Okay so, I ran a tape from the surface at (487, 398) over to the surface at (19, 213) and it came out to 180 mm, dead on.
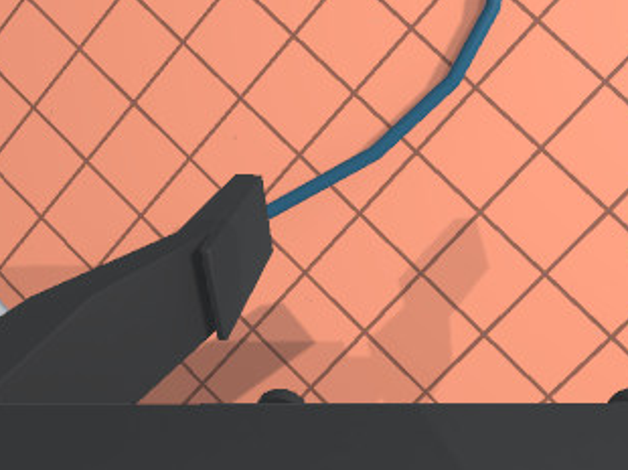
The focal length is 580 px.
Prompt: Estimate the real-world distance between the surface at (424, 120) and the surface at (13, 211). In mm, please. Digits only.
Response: 157

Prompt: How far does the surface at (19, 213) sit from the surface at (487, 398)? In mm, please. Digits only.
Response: 180

